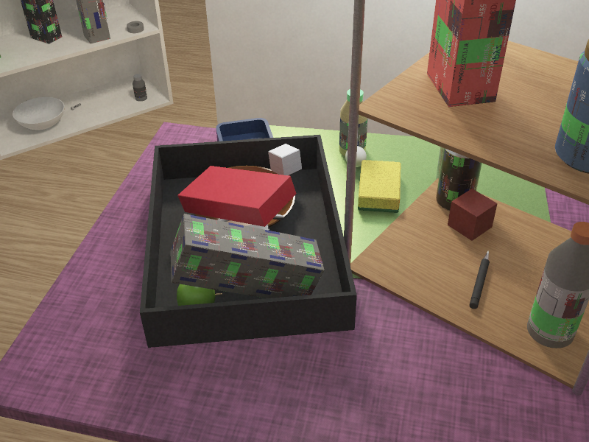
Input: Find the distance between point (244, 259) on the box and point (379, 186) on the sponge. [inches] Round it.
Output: 14 in.
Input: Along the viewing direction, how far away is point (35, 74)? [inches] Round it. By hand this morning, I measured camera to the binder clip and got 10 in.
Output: 104 in.
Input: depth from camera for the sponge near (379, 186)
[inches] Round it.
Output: 48 in.
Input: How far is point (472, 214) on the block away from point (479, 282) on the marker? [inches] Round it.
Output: 5 in.
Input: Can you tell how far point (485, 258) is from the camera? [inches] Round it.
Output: 44 in.
